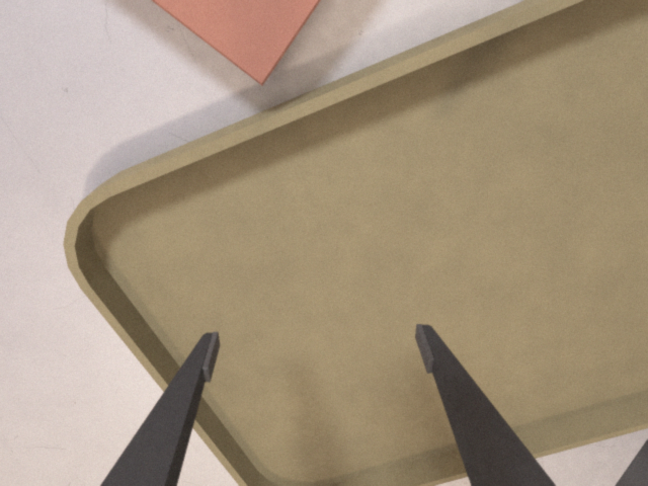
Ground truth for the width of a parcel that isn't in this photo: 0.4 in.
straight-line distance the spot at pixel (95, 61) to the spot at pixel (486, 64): 6.1 in
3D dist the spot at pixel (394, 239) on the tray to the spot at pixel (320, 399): 4.4 in
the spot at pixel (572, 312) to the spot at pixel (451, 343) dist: 2.6 in
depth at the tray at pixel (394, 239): 8.4 in
